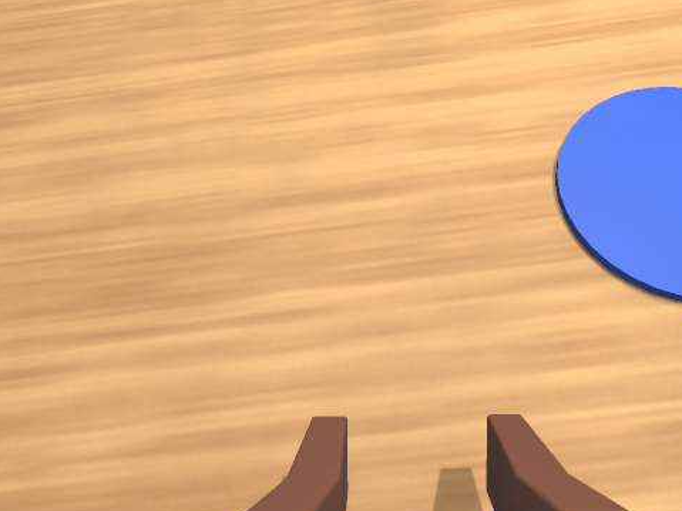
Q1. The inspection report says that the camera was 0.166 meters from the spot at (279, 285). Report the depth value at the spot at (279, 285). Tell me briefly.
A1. According to the information above, 0.166 meters.

